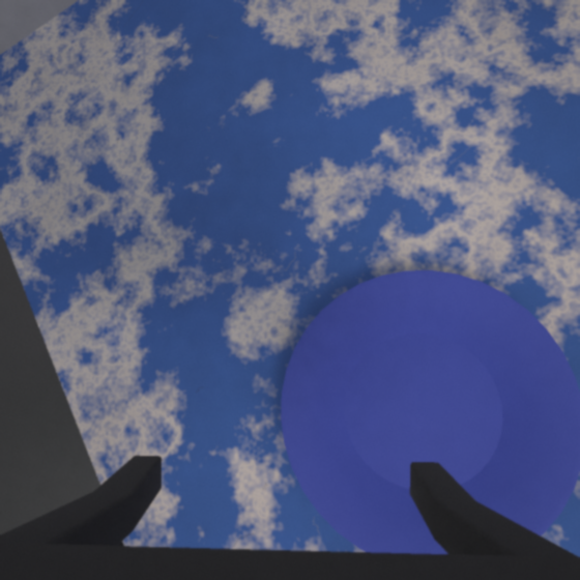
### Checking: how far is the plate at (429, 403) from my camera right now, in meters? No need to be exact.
0.25 metres

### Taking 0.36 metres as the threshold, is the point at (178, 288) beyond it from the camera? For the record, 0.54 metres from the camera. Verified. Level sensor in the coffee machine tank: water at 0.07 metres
yes

